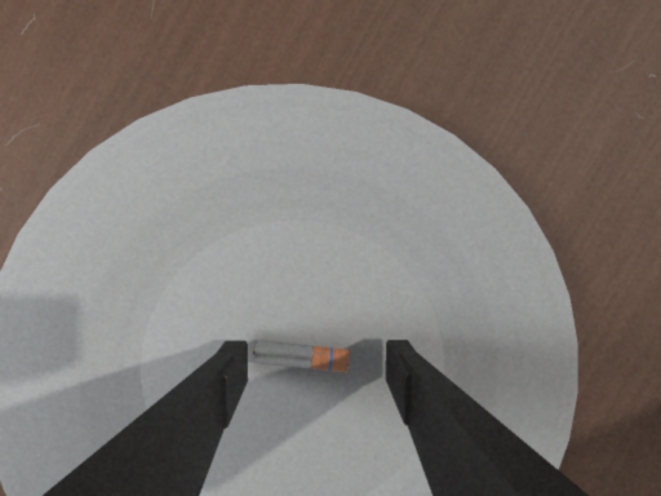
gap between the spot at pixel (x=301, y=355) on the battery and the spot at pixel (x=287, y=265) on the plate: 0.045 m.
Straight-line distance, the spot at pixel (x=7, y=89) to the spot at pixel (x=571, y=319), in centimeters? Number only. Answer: 29.3
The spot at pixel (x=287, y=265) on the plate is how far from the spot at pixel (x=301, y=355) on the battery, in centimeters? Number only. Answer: 4.5
